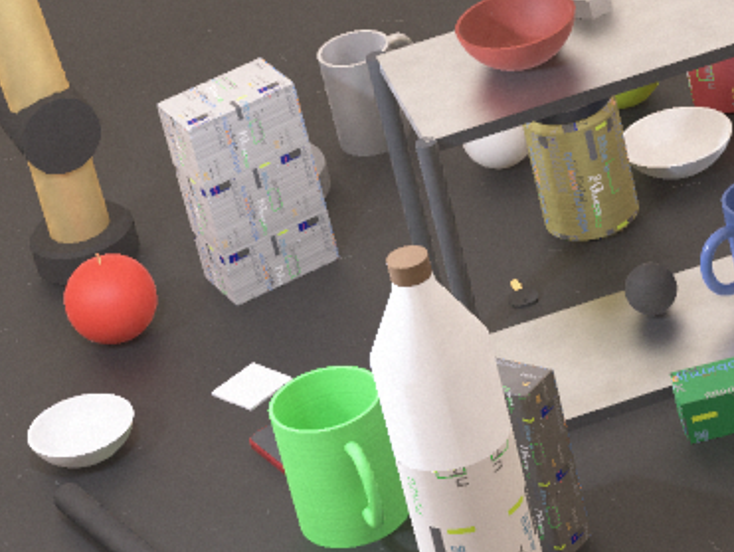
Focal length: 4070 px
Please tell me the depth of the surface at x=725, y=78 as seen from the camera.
3.55 m
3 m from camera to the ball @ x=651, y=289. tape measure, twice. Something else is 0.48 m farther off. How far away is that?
3.48 m
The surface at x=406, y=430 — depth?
2.67 m
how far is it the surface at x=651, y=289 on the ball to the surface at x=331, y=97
0.44 m
